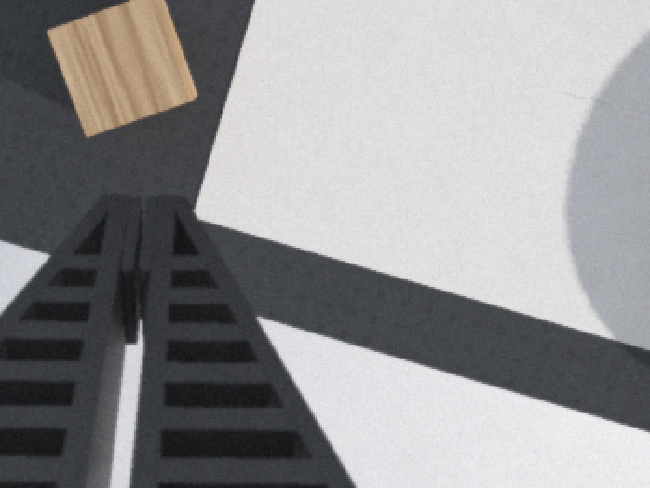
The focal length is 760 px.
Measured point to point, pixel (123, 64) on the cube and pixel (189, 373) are 15 centimeters apart.
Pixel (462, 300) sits 28 centimeters from the camera.
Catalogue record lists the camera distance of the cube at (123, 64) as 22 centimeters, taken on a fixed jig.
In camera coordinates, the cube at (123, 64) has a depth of 22 centimeters.
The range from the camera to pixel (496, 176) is 27 centimeters.
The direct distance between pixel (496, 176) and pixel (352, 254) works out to 6 centimeters.
